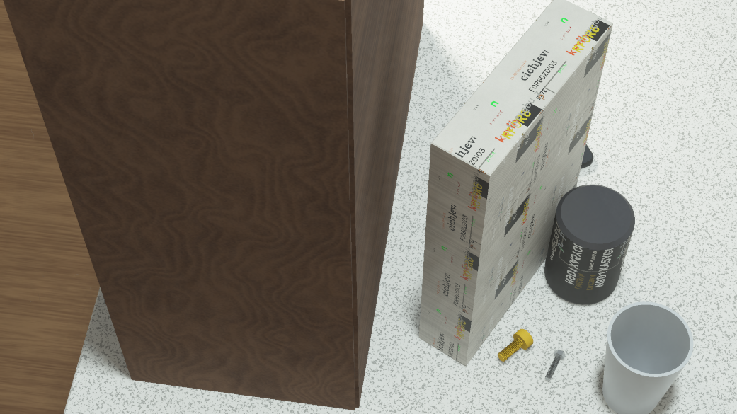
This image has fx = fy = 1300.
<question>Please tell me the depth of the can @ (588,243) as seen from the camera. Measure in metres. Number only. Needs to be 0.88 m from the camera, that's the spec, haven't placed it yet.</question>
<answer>1.205</answer>
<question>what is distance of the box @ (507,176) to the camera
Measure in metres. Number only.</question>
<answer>1.036</answer>
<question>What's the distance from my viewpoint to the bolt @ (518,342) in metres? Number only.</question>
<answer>1.255</answer>
